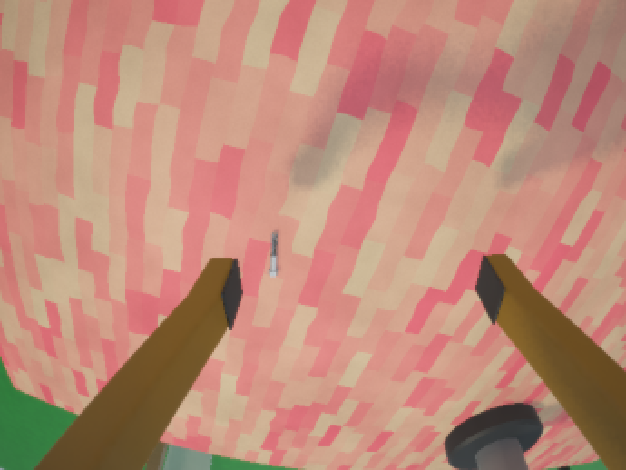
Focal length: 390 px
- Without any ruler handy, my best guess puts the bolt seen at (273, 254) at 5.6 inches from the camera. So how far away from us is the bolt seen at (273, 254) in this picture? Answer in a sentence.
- The depth at the bolt seen at (273, 254) is 7.4 inches.
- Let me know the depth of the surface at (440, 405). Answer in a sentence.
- Measured from the camera, the surface at (440, 405) is 10.3 inches away.
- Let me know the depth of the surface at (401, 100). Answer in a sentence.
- The distance from the camera to the surface at (401, 100) is 6 inches.
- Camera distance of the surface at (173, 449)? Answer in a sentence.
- The camera sees the surface at (173, 449) at a depth of 70.8 inches.
